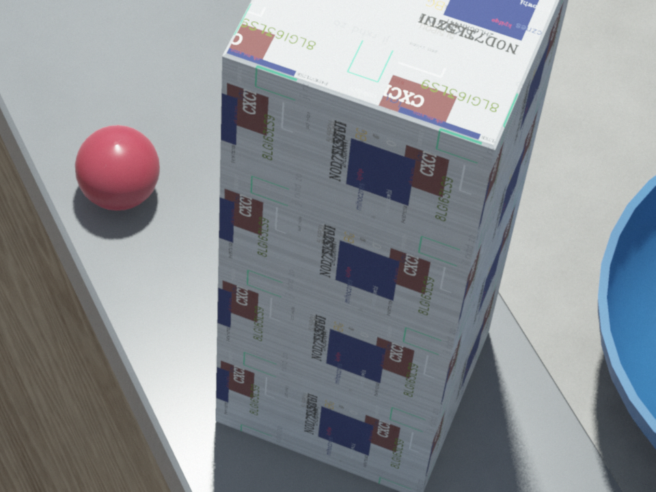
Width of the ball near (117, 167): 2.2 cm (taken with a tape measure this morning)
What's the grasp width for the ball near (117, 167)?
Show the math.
True span = 2.2 cm (given)
There's nothing to calculate: the width is 2.2 cm.
